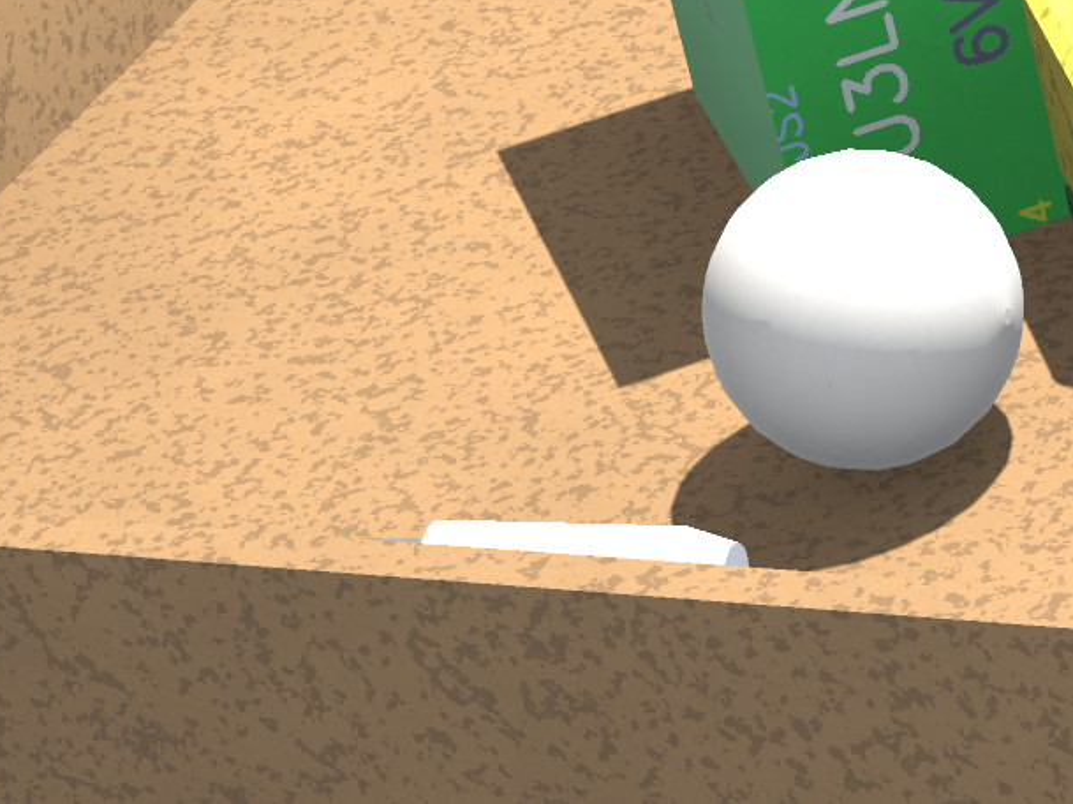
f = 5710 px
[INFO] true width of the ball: 3.9 cm
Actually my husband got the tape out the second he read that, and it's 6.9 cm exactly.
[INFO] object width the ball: 6.9 cm
